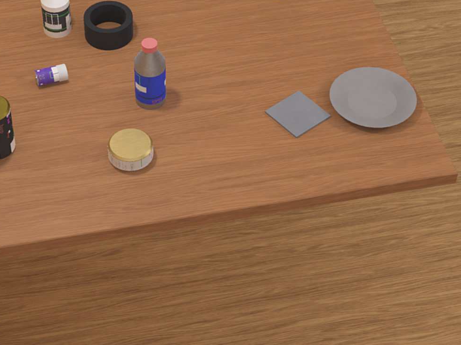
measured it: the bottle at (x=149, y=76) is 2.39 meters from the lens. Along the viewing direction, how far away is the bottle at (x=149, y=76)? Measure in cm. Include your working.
Distance from the camera = 239.0 cm, as given
There's nothing to calculate: the depth is 239.0 cm.
